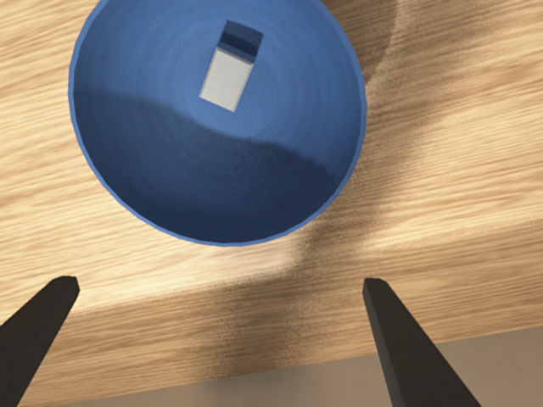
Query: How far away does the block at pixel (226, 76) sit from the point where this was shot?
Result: Its depth is about 26.2 cm.
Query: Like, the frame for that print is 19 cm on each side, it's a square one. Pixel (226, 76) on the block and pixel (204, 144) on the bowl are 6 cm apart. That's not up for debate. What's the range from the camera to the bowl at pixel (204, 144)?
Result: The depth is 29.6 cm.
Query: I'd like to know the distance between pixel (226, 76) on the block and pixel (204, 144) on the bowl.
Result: It comes to 6 cm.
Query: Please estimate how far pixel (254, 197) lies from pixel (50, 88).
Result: It comes to 16 cm.
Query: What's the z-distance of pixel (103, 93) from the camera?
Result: That's 24.6 cm.
